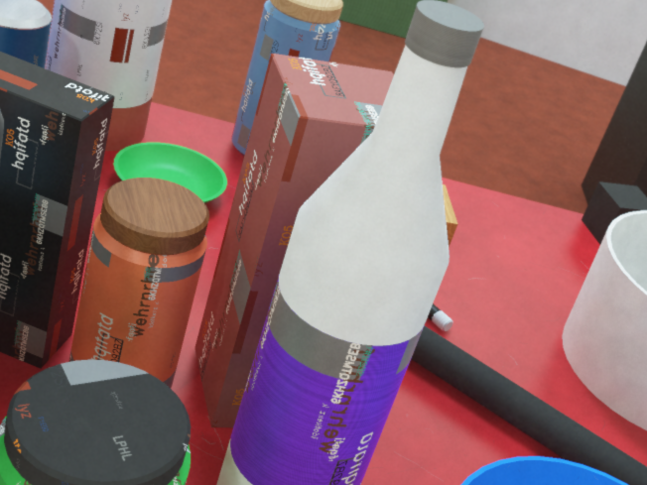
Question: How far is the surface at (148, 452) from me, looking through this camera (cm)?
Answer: Approx. 46.1cm

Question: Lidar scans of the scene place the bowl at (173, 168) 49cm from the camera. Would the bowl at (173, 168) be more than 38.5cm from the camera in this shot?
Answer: Yep

